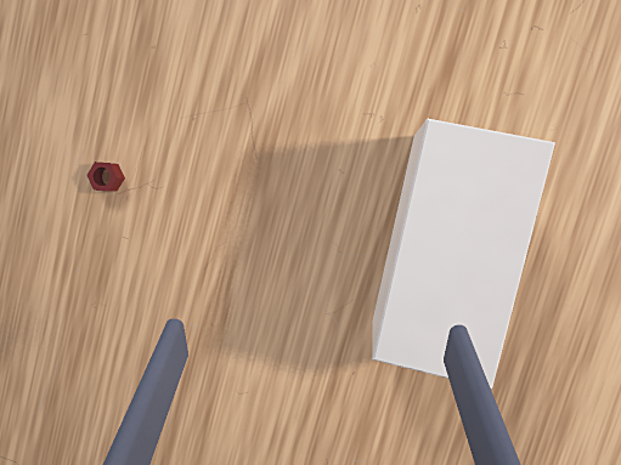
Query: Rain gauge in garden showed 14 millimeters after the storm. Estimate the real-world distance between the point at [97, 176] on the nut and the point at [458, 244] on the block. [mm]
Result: Just about 201 millimeters.
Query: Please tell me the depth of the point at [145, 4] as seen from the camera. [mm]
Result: Depth: 248 millimeters.
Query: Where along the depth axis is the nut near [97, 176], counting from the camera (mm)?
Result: Maybe 257 millimeters.
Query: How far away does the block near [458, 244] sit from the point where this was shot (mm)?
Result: 181 millimeters or so.
